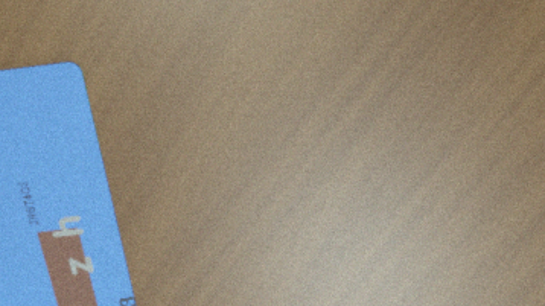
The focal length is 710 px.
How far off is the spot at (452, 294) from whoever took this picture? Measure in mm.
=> 219 millimeters
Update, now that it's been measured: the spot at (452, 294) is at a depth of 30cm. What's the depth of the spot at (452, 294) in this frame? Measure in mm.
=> 300 millimeters
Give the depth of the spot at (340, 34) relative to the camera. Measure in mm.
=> 256 millimeters
